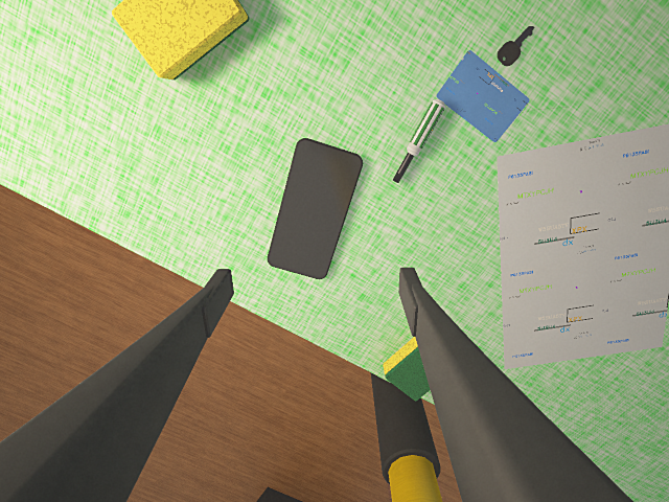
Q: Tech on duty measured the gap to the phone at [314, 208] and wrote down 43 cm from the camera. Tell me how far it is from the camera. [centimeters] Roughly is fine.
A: 43 cm
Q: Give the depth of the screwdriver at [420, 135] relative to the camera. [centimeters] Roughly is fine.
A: 39 cm
